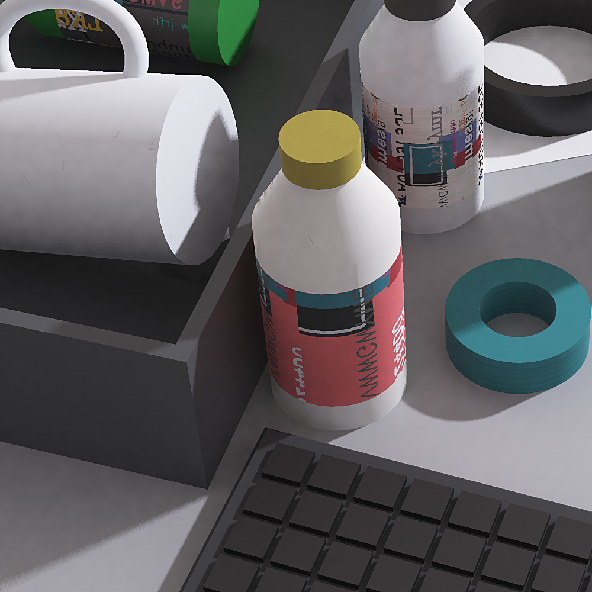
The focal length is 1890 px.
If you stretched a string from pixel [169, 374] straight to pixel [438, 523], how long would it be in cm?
11.6 centimeters
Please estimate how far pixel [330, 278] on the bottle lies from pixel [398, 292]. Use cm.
4.1 centimeters
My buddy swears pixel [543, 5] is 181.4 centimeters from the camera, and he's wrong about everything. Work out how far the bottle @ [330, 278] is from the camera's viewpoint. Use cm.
70.7 centimeters
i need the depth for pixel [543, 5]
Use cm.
93.4 centimeters
